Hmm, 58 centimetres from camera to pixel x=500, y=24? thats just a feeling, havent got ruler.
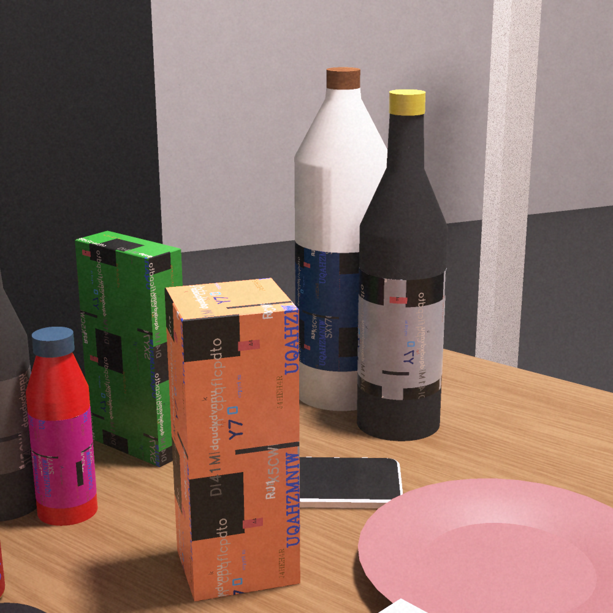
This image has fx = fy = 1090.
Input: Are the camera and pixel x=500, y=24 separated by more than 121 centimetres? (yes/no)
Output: yes
